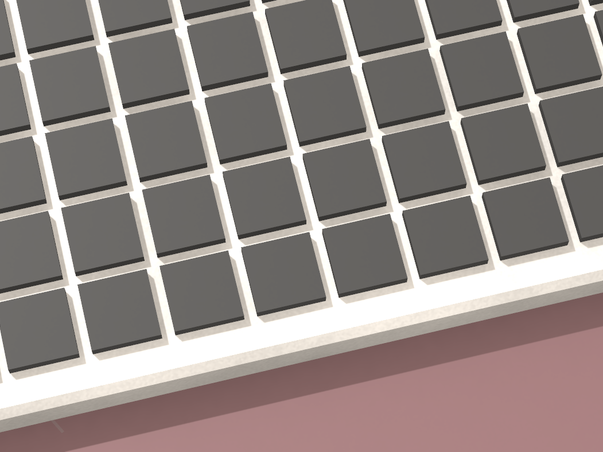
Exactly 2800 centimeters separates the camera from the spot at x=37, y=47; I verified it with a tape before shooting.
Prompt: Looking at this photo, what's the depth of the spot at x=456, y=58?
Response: 48.5 centimeters

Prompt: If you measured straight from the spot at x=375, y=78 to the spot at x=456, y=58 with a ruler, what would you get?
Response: 2 centimeters

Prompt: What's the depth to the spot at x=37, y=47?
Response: Roughly 48.6 centimeters. The 2800 centimeters figure must have the wrong number or unit.

